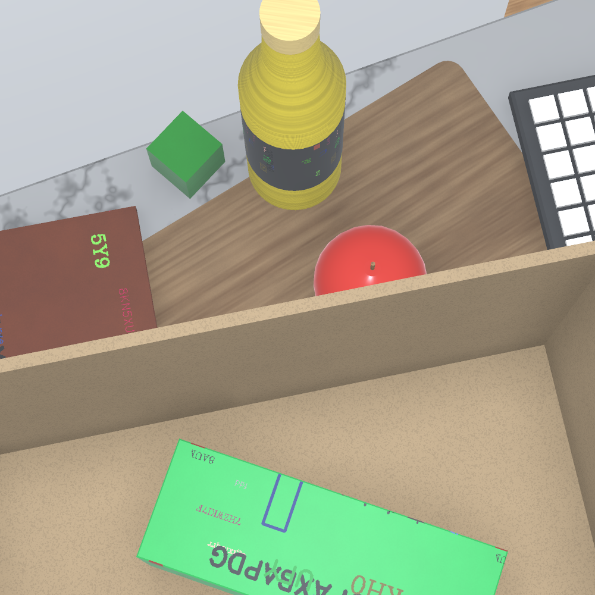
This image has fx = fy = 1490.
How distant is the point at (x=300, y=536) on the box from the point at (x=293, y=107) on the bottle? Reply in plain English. Around 23.6 centimeters, point to point.
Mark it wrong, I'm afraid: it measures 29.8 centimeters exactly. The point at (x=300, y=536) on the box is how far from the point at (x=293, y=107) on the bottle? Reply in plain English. Straight line: 29.8 centimeters.
